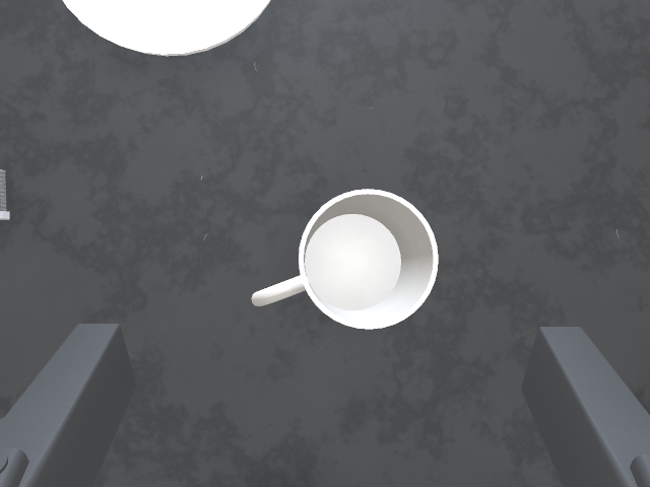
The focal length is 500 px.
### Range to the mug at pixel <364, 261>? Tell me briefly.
Roughly 15.3 inches.

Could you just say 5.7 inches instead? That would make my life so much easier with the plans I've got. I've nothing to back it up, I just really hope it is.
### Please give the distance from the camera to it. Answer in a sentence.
It's about 15.3 inches away.

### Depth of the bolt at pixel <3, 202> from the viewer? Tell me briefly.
Looks like 14.9 inches.

